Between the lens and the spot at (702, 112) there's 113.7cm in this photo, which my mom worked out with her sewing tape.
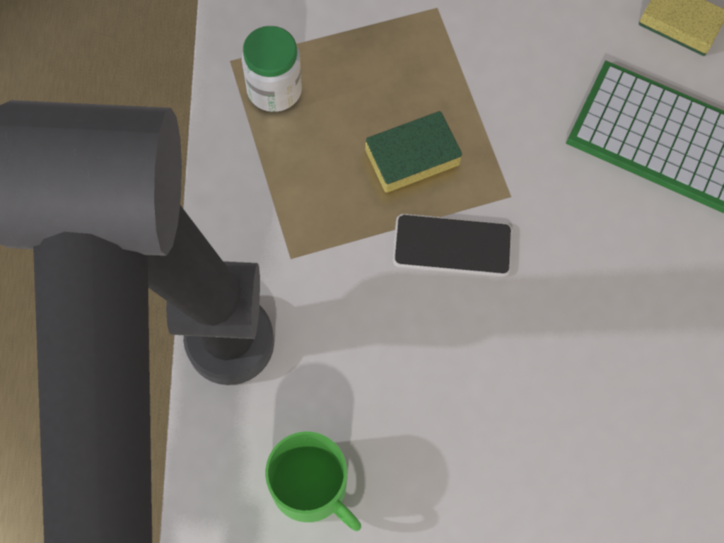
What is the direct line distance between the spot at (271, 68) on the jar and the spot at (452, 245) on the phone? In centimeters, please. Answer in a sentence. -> The segment joining the spot at (271, 68) on the jar and the spot at (452, 245) on the phone has a length of 26.2cm.
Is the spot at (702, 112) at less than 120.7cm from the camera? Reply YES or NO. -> YES
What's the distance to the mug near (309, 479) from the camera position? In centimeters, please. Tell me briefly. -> The camera depth at the mug near (309, 479) is 100.4cm.
